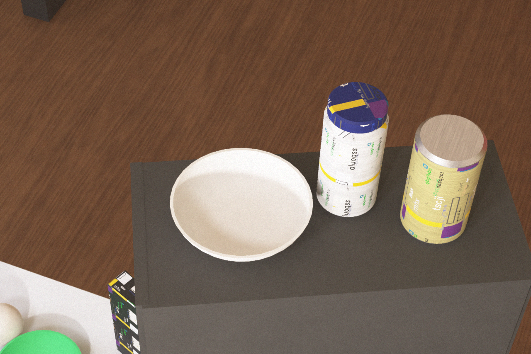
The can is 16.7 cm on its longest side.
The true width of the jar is 7.5 cm.
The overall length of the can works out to 16.7 cm.
